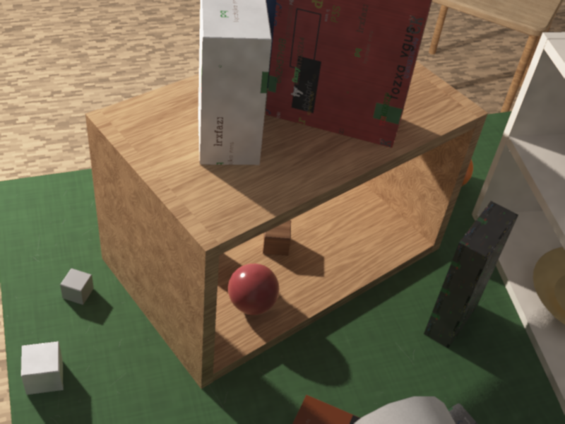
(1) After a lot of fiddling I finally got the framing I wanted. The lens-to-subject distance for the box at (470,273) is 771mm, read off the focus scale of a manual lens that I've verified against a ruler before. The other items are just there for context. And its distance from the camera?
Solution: 771mm
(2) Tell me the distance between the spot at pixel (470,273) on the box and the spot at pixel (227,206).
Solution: 265mm
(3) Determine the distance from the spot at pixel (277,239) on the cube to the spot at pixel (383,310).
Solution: 149mm
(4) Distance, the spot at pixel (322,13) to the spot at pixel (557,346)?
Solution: 467mm
